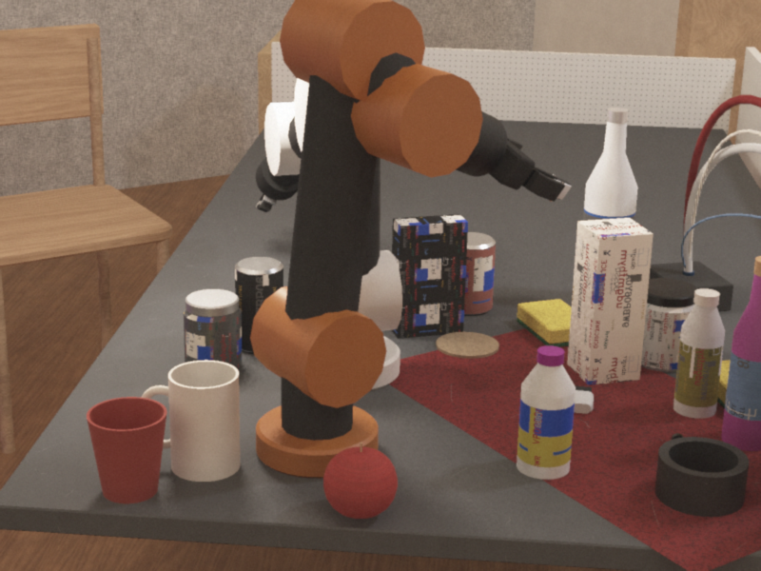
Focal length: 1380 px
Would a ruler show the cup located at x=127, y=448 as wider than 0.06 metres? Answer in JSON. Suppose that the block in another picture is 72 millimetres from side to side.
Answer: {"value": true}
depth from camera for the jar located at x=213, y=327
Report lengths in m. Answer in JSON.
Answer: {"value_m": 1.79}
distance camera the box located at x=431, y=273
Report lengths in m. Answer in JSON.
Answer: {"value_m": 1.94}
